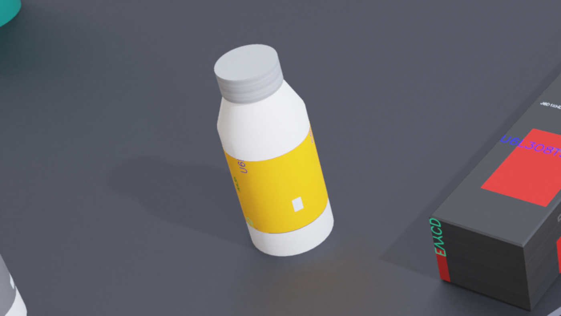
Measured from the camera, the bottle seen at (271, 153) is 525 mm away.
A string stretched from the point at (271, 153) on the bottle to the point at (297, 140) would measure 14 mm.
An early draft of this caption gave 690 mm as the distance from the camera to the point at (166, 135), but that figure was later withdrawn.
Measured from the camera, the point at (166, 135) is 674 mm away.
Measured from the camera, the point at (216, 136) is 661 mm away.
